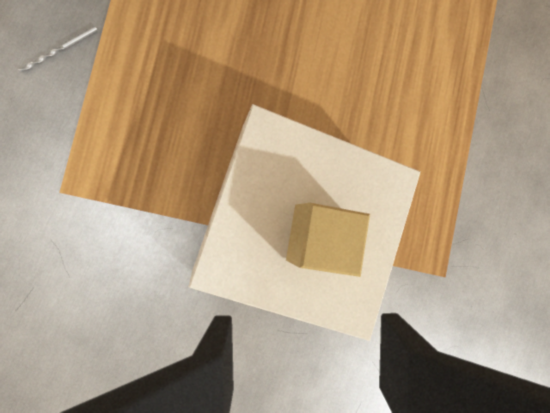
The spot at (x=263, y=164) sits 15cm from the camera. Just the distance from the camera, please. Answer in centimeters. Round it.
15
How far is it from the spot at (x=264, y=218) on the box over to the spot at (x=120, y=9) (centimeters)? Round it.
13
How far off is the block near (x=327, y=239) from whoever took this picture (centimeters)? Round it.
13
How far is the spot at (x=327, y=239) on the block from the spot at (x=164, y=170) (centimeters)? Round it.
9
